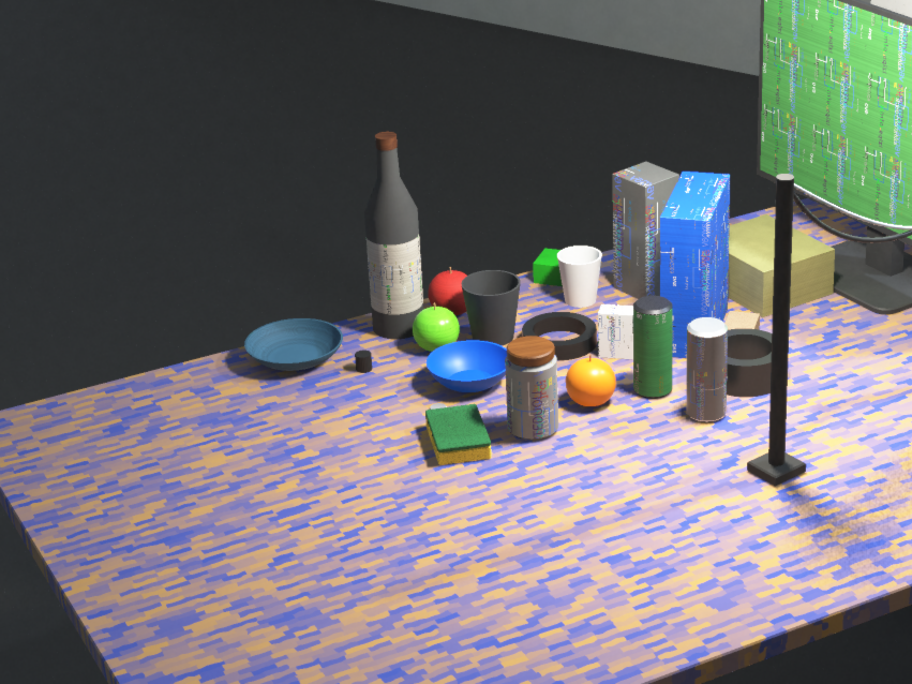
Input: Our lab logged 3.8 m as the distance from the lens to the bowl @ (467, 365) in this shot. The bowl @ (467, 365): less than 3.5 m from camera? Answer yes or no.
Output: No.
